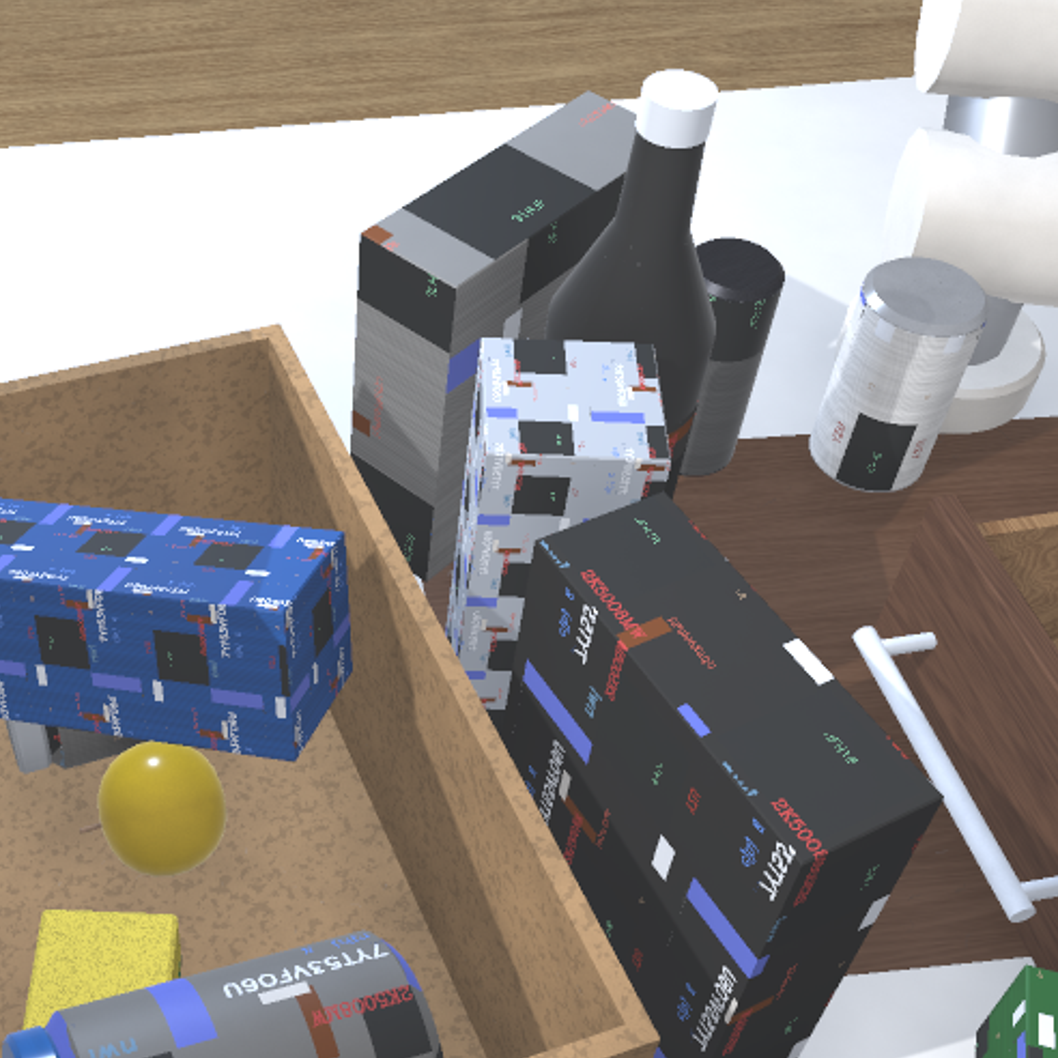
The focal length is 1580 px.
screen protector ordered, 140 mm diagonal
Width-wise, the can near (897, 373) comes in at 63 mm.
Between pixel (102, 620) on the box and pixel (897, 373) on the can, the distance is 478 mm.
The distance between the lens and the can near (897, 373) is 845 mm.
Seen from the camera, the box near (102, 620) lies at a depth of 607 mm.
